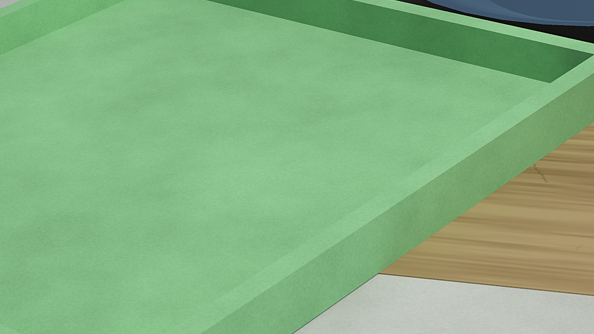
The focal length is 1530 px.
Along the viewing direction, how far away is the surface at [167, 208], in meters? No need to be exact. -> About 0.47m.
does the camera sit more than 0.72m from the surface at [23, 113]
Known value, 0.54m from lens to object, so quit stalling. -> No.
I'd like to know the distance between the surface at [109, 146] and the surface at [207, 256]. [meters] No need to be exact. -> About 0.09m.
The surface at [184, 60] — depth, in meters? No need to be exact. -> About 0.57m.
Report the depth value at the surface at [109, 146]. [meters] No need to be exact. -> About 0.51m.
